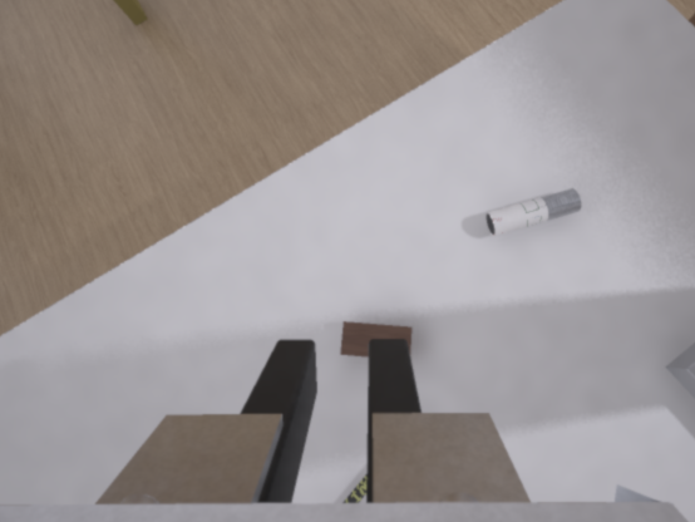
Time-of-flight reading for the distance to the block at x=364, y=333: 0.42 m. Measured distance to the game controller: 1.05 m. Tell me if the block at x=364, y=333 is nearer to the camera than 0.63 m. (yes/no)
yes
